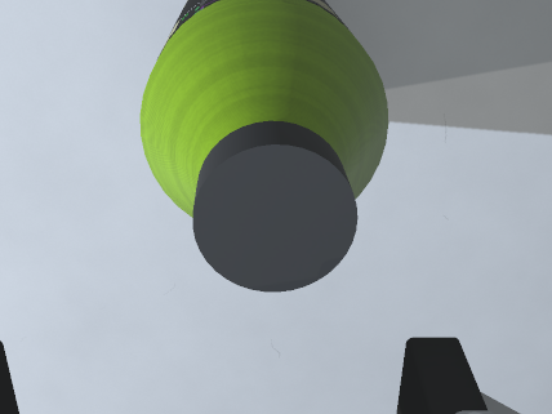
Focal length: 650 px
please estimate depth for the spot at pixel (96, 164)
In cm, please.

29.1

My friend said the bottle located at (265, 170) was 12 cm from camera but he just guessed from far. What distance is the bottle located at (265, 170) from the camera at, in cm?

11.3

